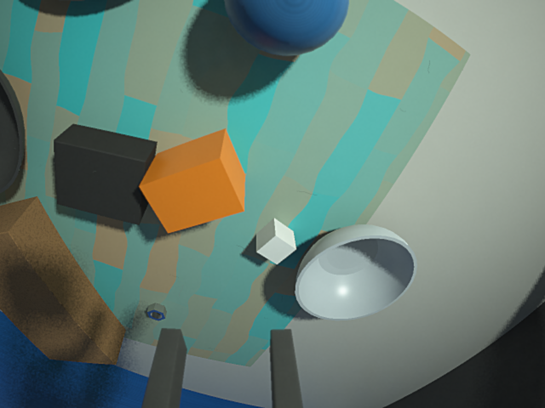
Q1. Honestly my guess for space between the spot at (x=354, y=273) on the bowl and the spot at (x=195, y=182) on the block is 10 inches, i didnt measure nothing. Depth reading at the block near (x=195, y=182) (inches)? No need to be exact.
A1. About 8 inches.

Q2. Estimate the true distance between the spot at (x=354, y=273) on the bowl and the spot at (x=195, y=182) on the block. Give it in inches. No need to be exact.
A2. About 8 inches.

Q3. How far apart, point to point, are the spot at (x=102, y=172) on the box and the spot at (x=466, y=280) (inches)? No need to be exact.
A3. About 16 inches.

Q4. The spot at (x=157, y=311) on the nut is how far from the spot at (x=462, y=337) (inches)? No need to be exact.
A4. About 18 inches.

